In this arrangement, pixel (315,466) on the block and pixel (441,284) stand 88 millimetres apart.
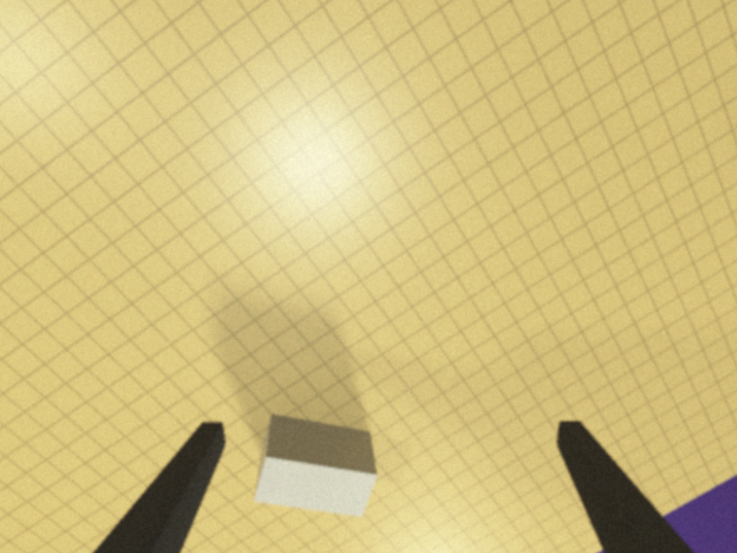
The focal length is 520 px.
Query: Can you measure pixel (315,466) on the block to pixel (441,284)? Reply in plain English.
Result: As the crow flies, pixel (315,466) on the block to pixel (441,284) is 88 millimetres.
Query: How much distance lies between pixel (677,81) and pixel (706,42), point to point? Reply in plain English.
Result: Pixel (677,81) and pixel (706,42) are 16 millimetres apart.
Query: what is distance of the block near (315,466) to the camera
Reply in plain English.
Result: The z-distance from the camera to the block near (315,466) is 202 millimetres.
